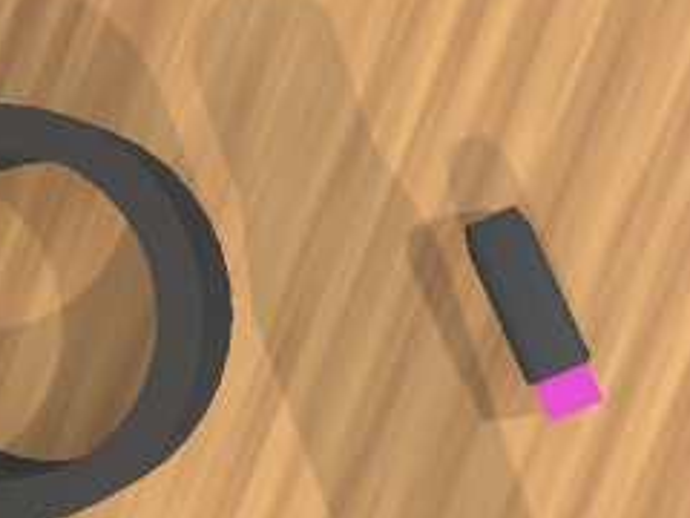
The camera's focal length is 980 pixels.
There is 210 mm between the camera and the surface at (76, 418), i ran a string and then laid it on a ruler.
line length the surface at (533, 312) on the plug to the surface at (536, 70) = 49 mm
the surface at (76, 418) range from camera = 210 mm
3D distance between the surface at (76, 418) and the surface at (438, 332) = 80 mm
